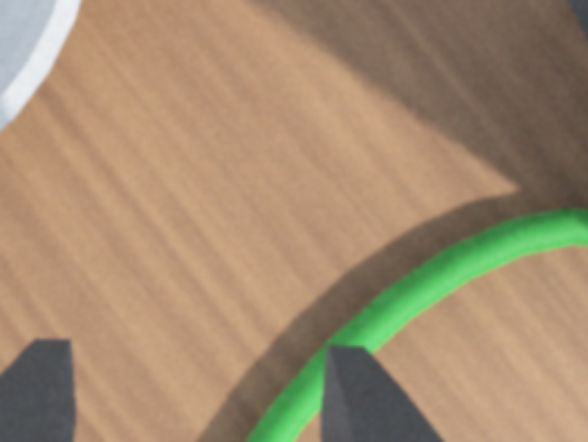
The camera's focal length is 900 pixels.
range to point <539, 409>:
157 mm
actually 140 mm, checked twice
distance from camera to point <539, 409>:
140 mm
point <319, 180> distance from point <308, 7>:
25 mm
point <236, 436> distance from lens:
133 mm
